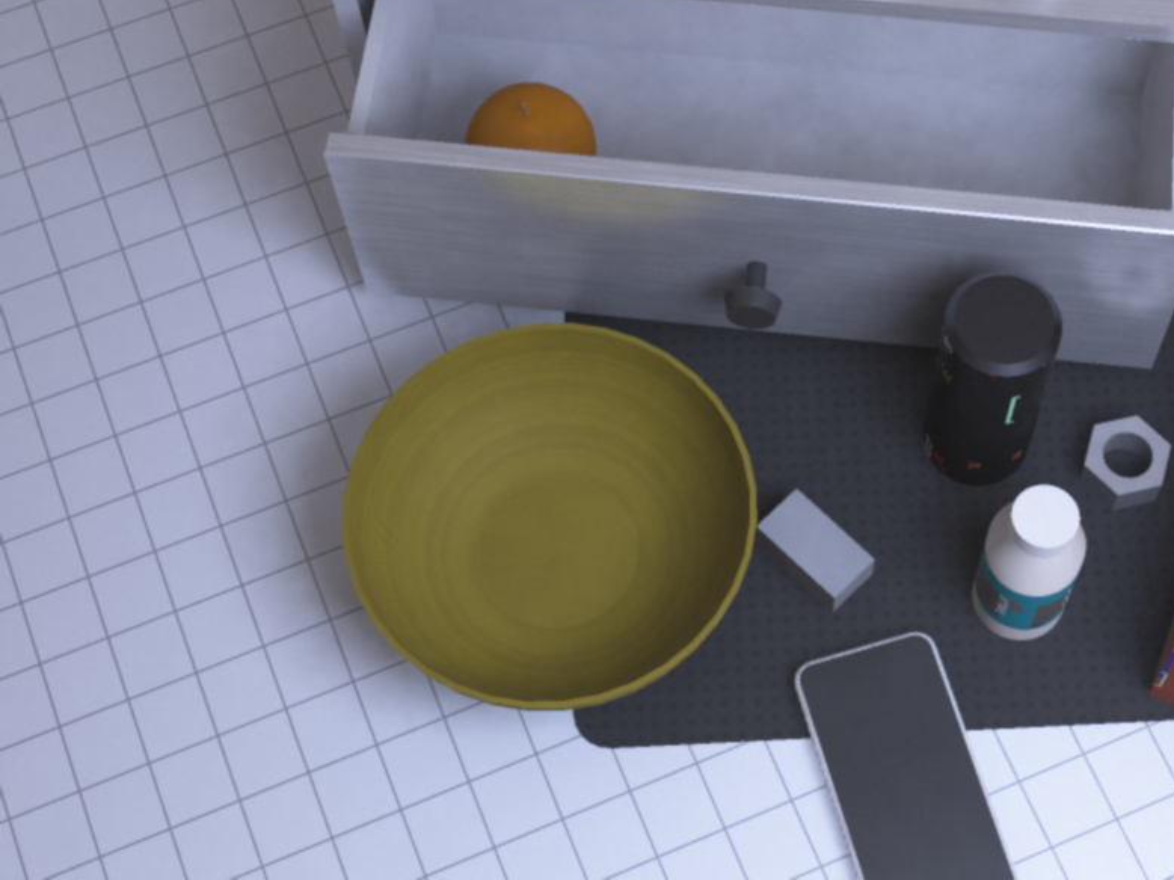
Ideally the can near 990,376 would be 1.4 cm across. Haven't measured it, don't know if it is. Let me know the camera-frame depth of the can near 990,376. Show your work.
Real size ~ 5.2 cm
Opposite edges: (935, 365), (1045, 392)
Apparent size = sqrt((1045 - 935)**2 + (392 - 365)**2) = 113 px
Focal length ~ 2220 px
Depth = focal length * real size / apparent size = 2220 * 5.2 / 113 = 102.2 cm
